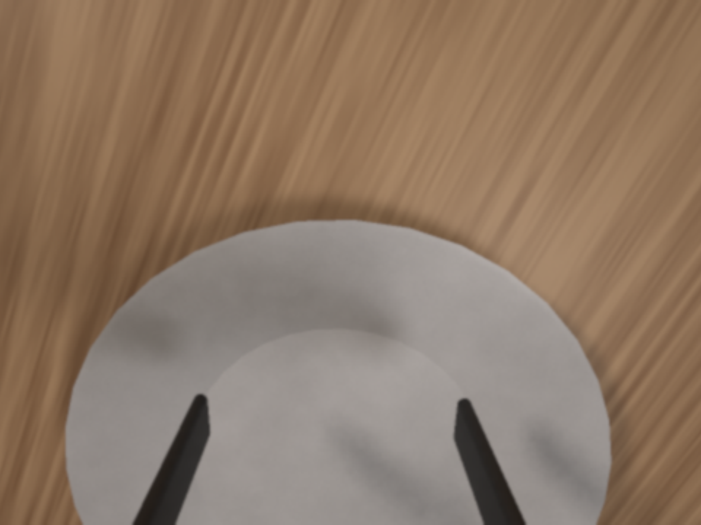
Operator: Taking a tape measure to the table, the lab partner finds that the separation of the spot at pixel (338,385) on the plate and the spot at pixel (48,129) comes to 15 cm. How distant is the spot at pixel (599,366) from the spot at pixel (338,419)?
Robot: 11.2 cm
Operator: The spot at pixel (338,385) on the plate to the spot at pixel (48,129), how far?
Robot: Straight line: 15 cm.
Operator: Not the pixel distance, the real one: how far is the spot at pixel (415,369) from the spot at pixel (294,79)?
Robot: 12.3 cm
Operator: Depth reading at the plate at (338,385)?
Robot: That's 19.7 cm.
